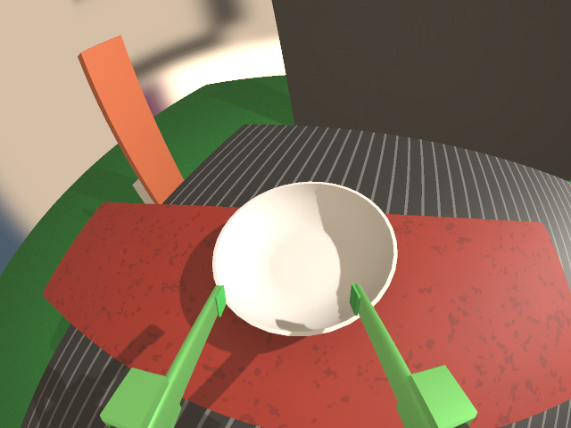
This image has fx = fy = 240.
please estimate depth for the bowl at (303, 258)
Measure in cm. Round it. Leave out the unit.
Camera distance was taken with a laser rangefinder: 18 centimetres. 18
